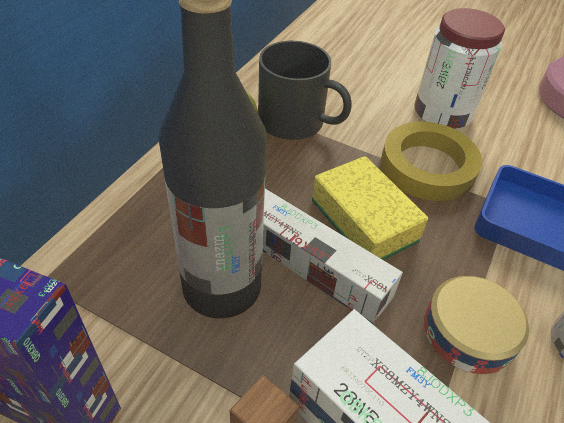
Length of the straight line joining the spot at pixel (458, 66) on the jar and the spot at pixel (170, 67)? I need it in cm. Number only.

62.1

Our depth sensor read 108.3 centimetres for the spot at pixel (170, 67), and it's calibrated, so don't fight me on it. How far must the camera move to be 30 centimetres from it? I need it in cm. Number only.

78.3

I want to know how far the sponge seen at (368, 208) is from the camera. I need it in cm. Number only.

54.9

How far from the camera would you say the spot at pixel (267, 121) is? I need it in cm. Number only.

67.5

